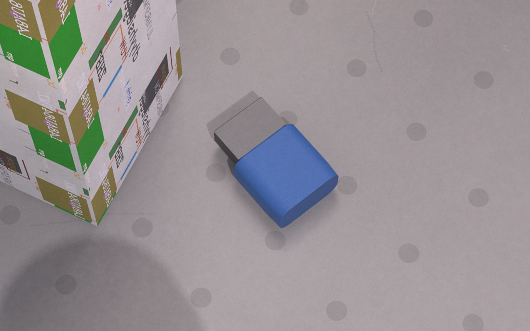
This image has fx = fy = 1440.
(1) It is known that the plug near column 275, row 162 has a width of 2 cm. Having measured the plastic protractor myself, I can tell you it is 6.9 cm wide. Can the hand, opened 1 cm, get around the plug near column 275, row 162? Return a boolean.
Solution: false
